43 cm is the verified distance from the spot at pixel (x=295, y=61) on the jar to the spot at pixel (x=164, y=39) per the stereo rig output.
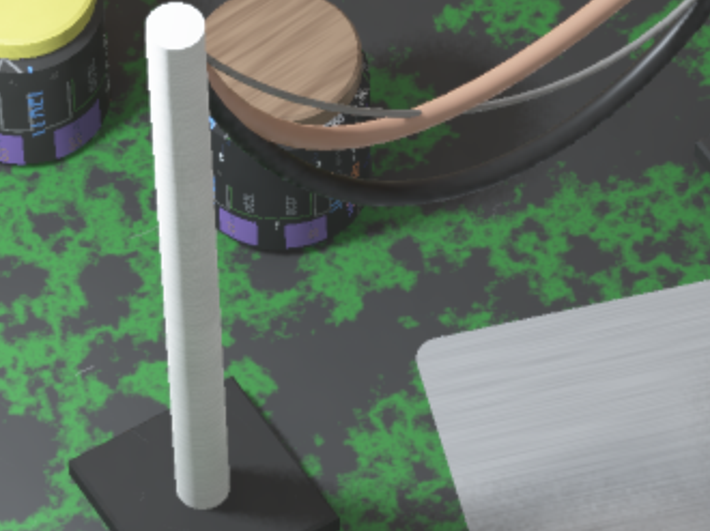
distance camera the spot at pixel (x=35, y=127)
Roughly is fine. 418 cm
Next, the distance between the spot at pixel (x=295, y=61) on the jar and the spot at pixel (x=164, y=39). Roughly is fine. 43 cm
